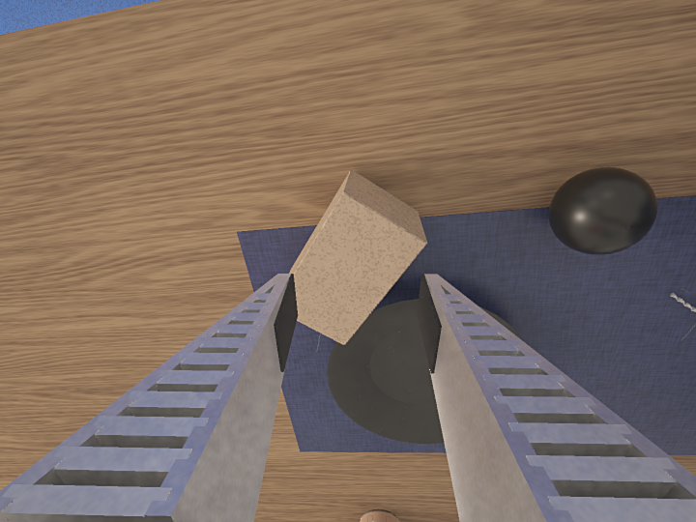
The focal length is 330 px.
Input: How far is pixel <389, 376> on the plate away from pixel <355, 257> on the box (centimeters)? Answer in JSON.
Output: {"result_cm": 16.7}
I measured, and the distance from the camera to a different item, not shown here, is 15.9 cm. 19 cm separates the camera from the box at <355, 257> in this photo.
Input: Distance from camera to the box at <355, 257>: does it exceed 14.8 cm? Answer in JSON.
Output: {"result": true}
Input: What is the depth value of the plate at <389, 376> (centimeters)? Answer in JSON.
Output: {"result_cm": 30}
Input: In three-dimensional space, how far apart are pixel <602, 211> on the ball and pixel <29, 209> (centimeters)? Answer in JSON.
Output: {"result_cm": 38.9}
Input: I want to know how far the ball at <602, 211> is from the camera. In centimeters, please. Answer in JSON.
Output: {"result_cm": 17.4}
